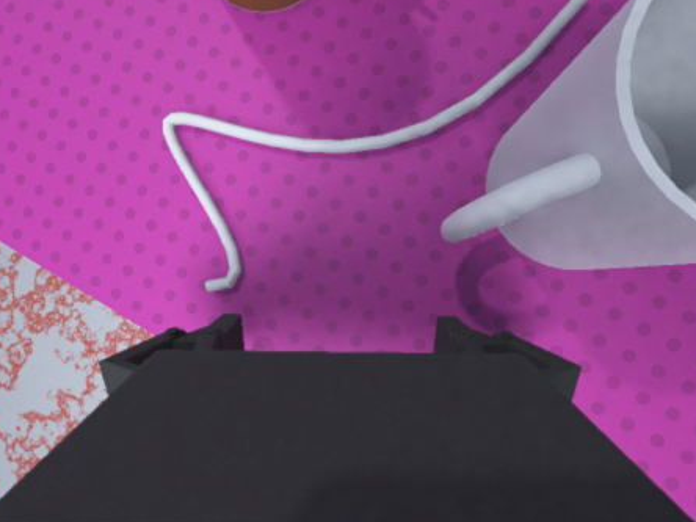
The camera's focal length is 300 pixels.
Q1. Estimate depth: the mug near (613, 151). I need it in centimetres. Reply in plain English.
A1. Measured from the camera, the mug near (613, 151) is 8 centimeters away.

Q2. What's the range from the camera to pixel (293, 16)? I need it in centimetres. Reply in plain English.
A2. Along the camera's viewing axis, pixel (293, 16) is 16.8 centimeters out.

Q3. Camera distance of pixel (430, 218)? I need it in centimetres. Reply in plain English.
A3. The camera sees pixel (430, 218) at a depth of 15.5 centimeters.

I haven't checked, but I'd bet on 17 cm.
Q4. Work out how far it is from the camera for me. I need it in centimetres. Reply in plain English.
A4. Pixel (430, 218) is at a depth of 15.5 centimeters.

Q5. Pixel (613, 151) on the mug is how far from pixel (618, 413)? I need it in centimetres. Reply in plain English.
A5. Going straight from pixel (613, 151) on the mug to pixel (618, 413) covers 13.2 centimeters.

